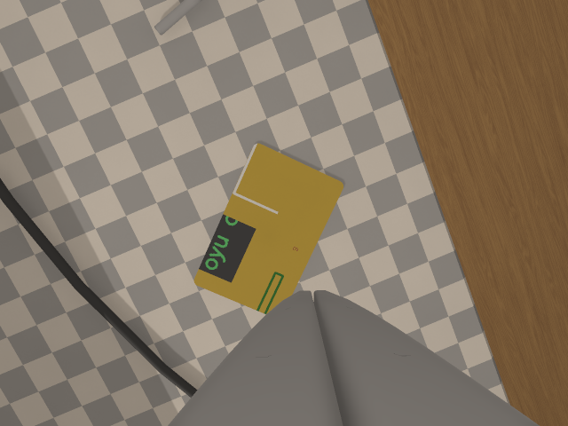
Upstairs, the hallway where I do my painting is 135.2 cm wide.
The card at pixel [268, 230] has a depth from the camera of 19.4 cm.
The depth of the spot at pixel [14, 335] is 19.7 cm.
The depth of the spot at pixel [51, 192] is 18.7 cm.
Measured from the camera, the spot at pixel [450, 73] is 94.4 cm away.
